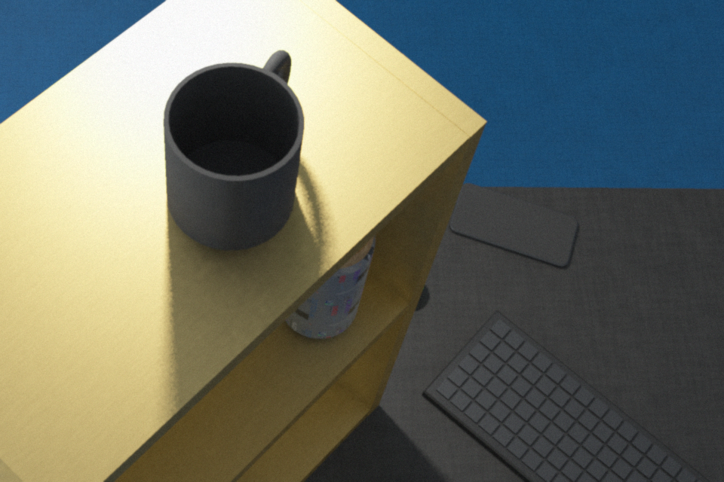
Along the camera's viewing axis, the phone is 1400 millimetres out.
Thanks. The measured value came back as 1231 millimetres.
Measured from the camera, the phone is 1231 millimetres away.
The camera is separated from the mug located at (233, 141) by 681 millimetres.
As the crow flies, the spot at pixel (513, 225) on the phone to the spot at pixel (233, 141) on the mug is 595 millimetres.
